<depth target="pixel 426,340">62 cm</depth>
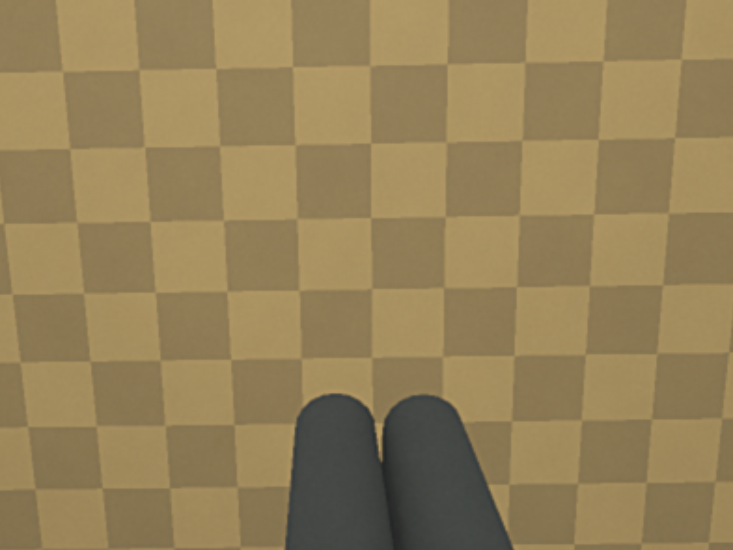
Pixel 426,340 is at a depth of 62 cm.
